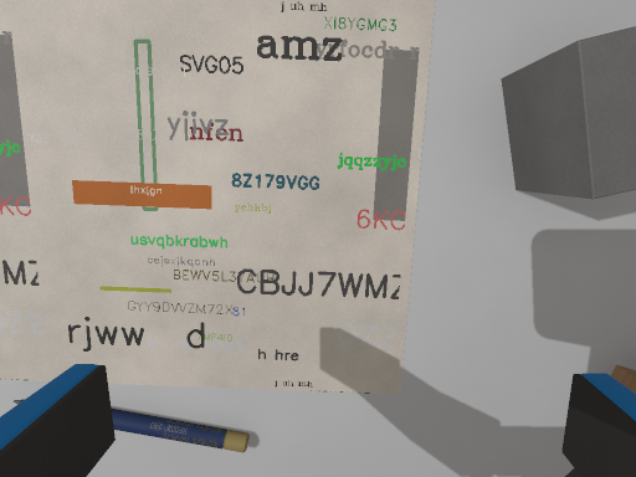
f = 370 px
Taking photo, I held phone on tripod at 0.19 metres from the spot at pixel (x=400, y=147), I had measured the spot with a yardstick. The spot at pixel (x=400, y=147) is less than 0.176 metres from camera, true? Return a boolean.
False
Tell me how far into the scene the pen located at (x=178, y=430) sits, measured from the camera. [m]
About 0.212 metres.
